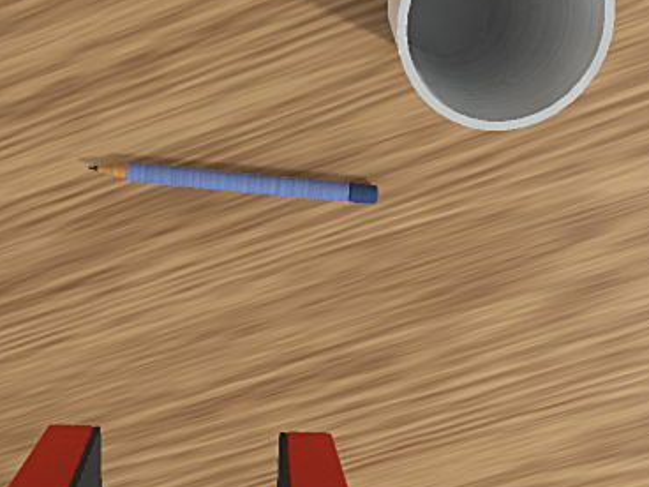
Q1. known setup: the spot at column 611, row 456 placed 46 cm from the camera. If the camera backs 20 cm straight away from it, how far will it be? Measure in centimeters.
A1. 66 cm

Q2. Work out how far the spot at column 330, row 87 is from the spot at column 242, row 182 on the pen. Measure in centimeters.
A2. approximately 6 cm

